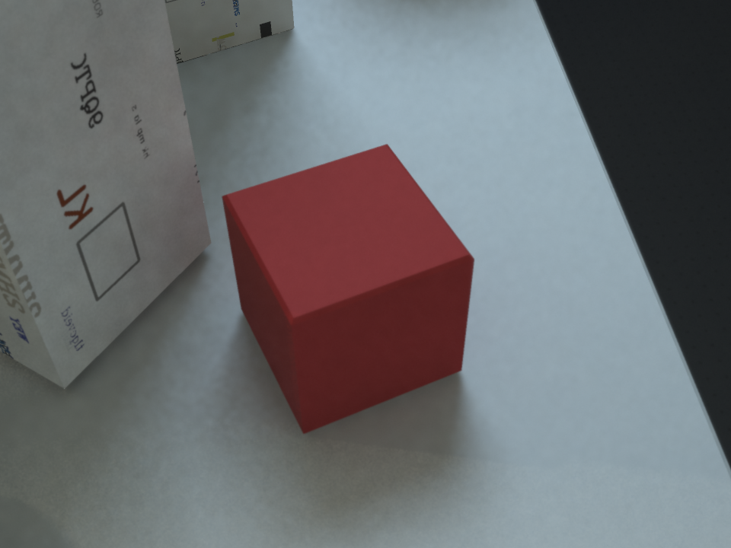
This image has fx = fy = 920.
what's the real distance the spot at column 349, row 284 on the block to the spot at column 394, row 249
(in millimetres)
The 3D distance between the spot at column 349, row 284 on the block and the spot at column 394, row 249 comes to 15 mm.
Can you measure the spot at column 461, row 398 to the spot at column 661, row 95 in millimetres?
The straight-line distance between the spot at column 461, row 398 and the spot at column 661, row 95 is 1378 mm.
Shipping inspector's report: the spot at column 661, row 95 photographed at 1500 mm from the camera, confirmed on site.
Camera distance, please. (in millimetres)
The spot at column 661, row 95 has a depth from the camera of 1500 mm.
